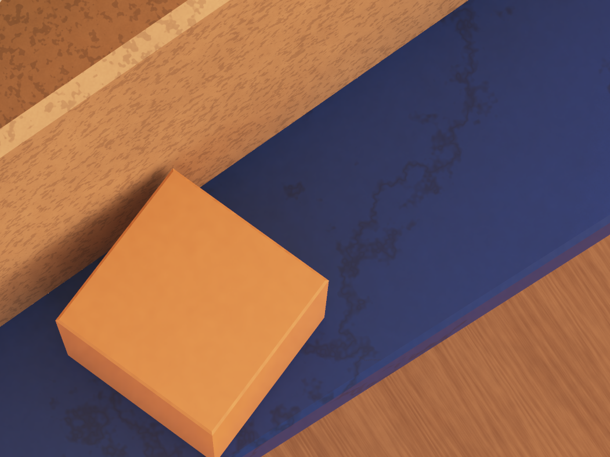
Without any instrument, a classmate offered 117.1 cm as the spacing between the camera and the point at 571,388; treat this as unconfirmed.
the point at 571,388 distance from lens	151.5 cm
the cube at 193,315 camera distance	81.6 cm
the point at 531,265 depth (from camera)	88 cm
